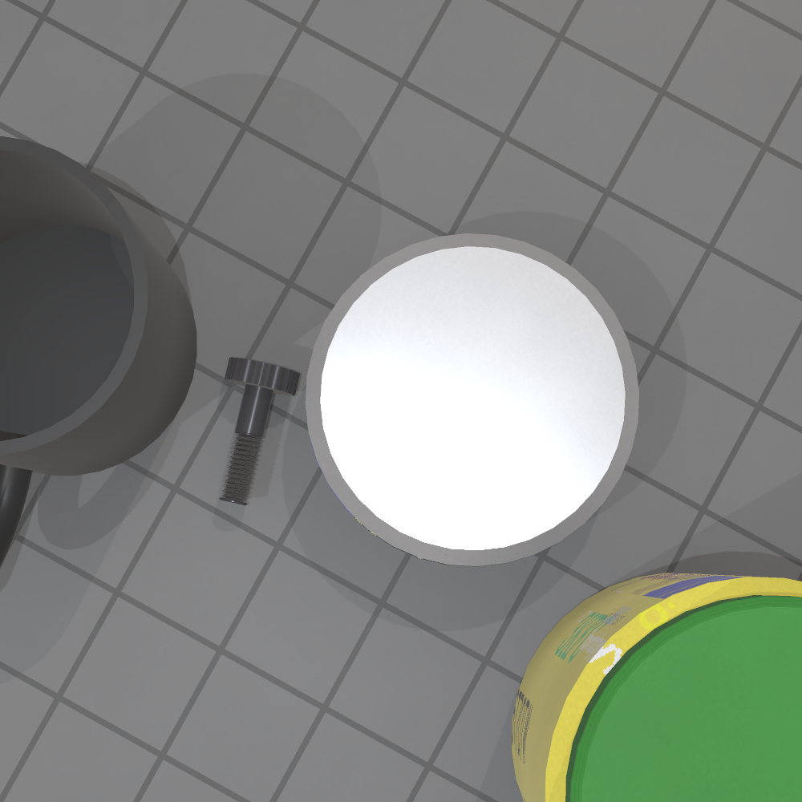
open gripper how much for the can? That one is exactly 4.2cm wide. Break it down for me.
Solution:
Physical size = 4.2 cm, as given
No estimate is needed, so the answer is 4.2 cm.
